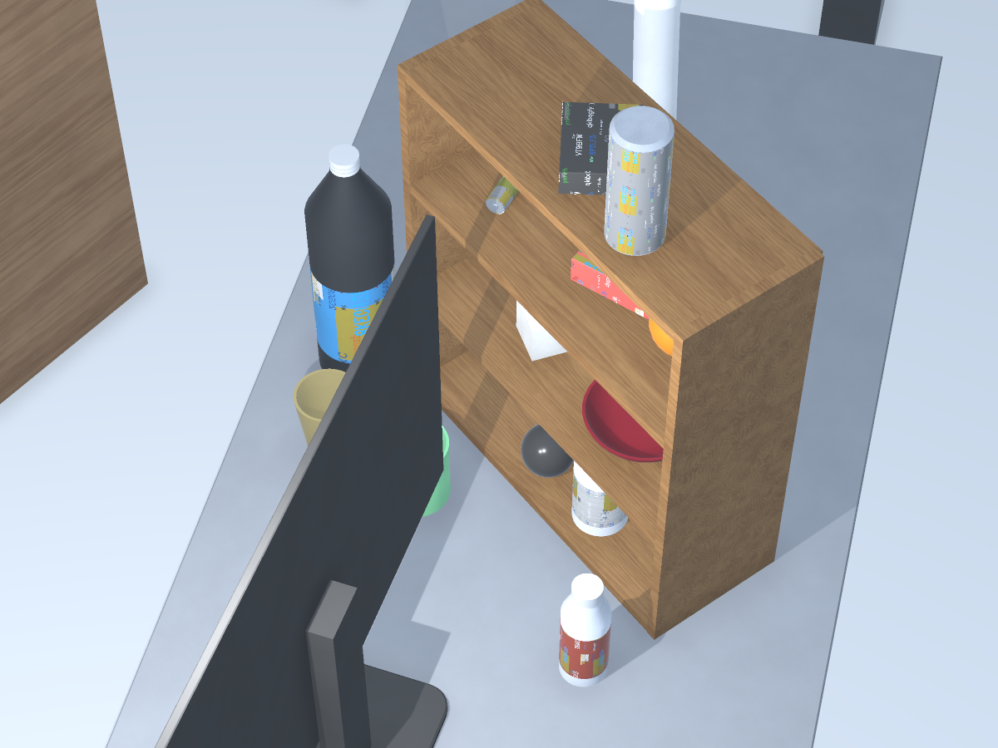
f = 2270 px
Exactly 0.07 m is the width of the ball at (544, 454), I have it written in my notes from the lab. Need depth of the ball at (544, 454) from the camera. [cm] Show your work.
Physical size = 7.0 cm (as stated)
Endpoints: (524, 437), (560, 473)
Apparent size = √((560 - 524)² + (473 - 437)²) = 51 px
Distance = focal length · physical size / apparent size = 2270 · 7.0 / 51 = 311.6 cm
